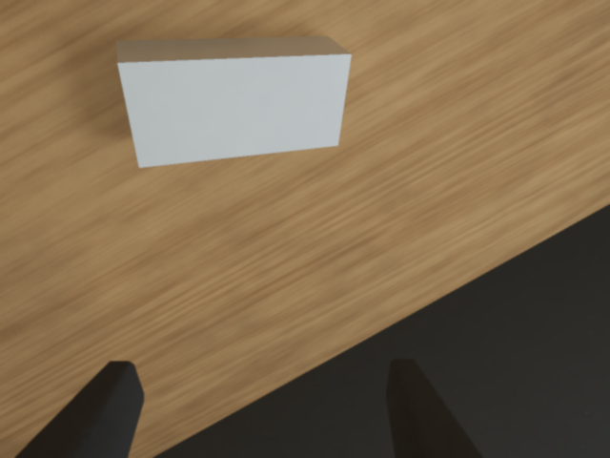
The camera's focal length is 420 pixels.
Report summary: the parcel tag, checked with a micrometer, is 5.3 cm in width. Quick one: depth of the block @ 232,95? 20.8 cm
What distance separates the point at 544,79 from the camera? 31.7 cm
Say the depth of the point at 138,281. 30.5 cm
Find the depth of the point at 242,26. 21.8 cm
